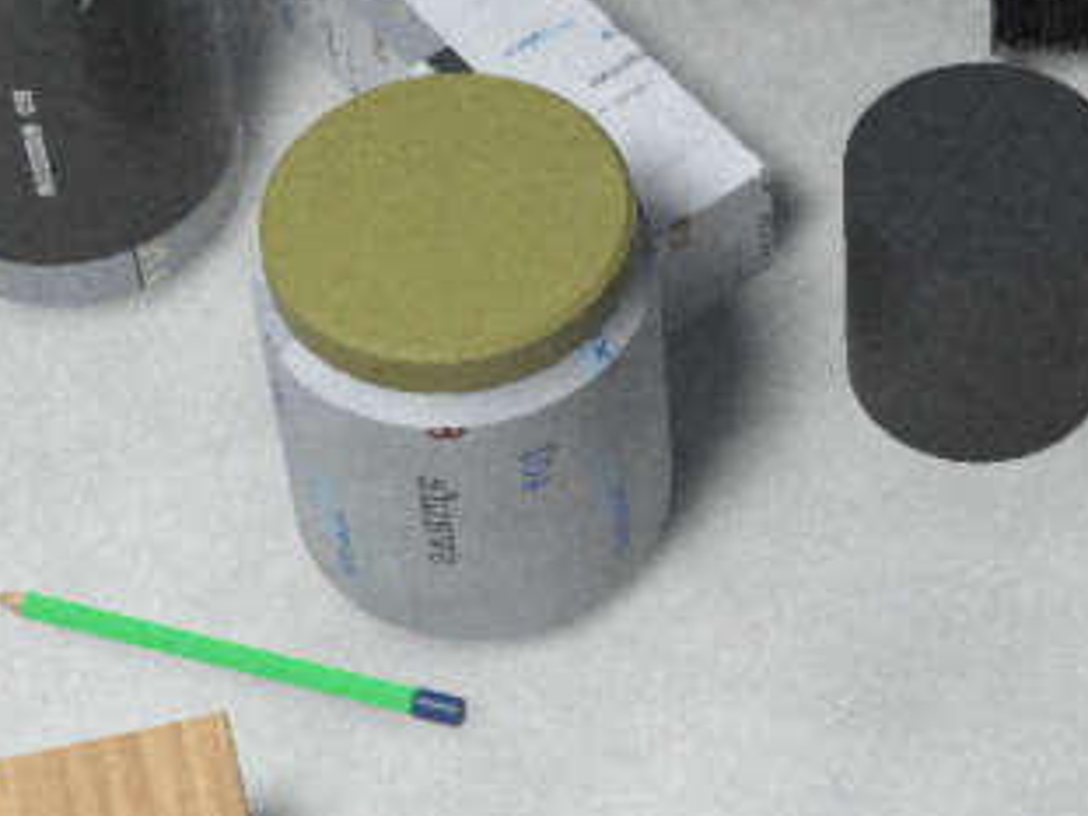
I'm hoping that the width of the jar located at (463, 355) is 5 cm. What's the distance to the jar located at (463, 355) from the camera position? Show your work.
True span: about 8.6 cm
Edge pixels: (266, 370), (660, 341)
Span in pixels = sqrt((660 - 266)^2 + (370 - 341)^2) = 395 px
Focal length: about 4130 px
Depth = focal length * true span / span in pixels = 4130 * 8.6 / 395 = 89.9 cm
